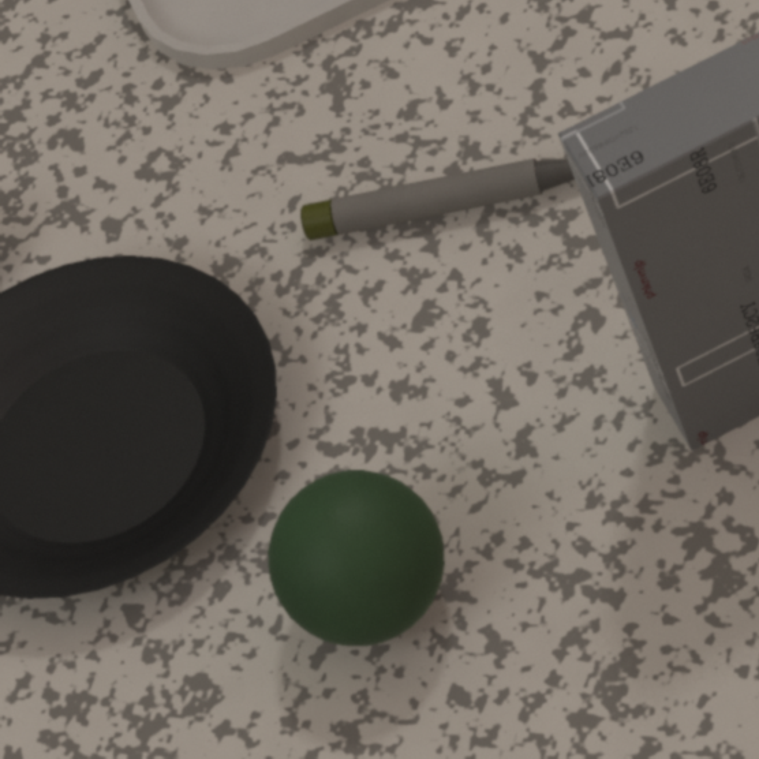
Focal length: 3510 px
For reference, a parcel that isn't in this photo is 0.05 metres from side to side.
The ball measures 0.07 metres across.
